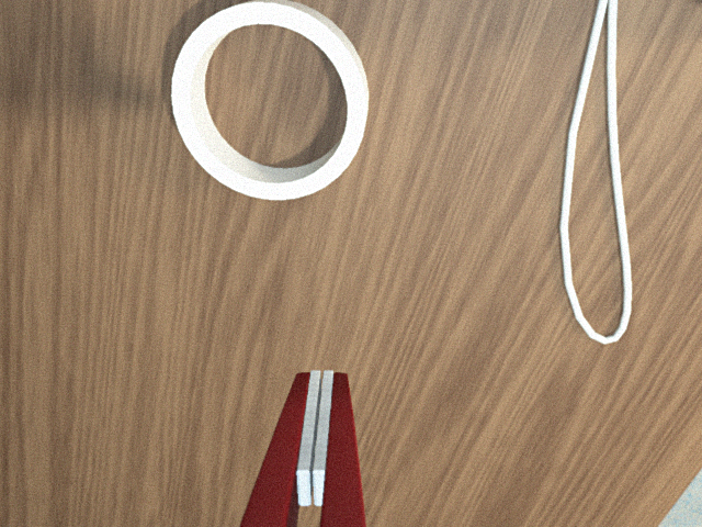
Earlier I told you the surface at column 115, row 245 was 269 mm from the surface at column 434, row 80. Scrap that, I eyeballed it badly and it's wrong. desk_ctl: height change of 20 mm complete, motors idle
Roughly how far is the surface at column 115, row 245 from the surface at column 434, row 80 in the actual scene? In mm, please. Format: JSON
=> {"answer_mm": 206}
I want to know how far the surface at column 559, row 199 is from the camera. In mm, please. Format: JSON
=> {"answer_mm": 323}
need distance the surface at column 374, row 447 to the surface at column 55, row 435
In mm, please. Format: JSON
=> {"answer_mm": 227}
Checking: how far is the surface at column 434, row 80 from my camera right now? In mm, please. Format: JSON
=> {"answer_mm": 299}
